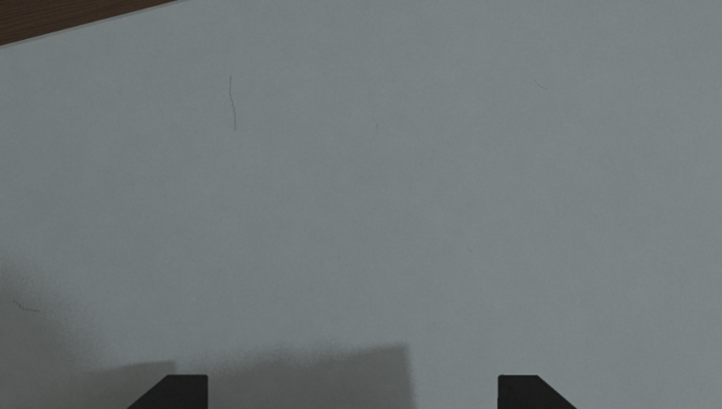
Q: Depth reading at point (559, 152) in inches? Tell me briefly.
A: Roughly 6 inches.
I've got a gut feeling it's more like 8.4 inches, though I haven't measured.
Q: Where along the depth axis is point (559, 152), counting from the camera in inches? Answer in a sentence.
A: The depth is 6 inches.
